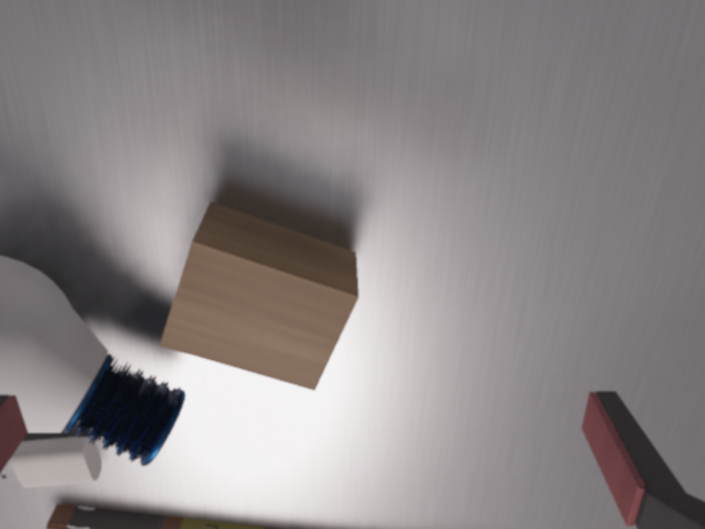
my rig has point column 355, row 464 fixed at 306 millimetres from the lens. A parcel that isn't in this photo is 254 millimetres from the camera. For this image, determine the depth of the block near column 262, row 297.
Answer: The depth is 220 millimetres.
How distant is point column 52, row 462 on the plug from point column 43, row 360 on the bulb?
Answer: I get 93 millimetres.
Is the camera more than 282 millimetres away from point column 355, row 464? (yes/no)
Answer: Yes.
